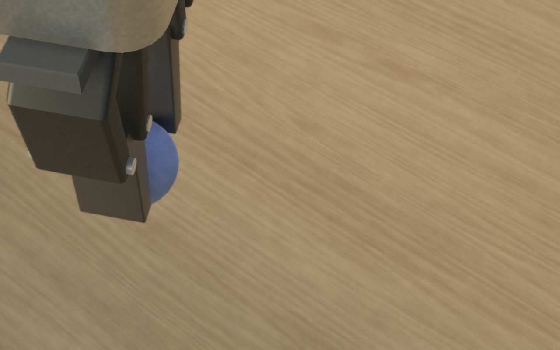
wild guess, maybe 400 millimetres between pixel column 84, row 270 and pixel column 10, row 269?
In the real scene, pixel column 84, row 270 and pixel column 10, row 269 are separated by 101 millimetres, point to point.
